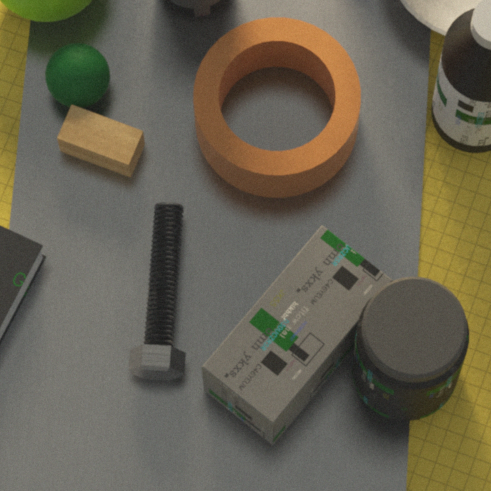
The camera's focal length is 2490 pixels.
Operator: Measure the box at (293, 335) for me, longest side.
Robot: approx. 13 cm
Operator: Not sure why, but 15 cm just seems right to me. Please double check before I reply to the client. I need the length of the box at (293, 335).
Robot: approx. 13 cm
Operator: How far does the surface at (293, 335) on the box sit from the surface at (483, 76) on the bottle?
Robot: approx. 20 cm
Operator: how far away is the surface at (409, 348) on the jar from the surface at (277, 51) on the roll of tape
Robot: approx. 25 cm
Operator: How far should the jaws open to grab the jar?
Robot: approx. 7 cm
